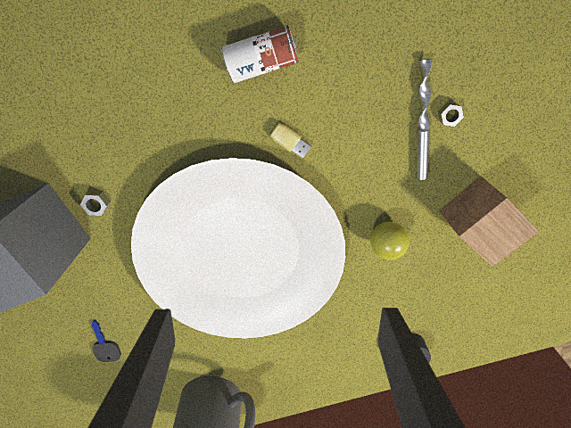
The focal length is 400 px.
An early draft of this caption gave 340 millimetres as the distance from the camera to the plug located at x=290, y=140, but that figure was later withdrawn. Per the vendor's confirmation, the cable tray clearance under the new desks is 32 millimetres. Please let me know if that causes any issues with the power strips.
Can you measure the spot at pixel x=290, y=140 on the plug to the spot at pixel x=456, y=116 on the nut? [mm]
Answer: My estimate is 135 millimetres.
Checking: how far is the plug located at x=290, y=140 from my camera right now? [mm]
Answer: Around 327 millimetres.
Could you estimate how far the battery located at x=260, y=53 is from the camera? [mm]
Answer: Depth: 279 millimetres.
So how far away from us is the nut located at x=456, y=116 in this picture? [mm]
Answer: Close to 324 millimetres.
